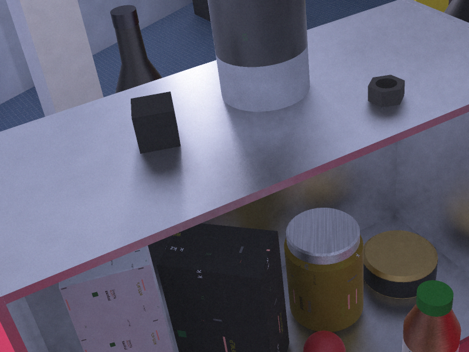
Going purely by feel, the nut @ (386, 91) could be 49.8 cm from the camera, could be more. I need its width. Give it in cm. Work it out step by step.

Depth ≈ 50.1 cm
Endpoints: (367, 90), (404, 90)
Apparent size = 404 − 367 = 37 px
Focal length ≈ 640 px
Real size = depth × apparent size / focal length = 50.1 × 37 / 640 = 2.9 cm
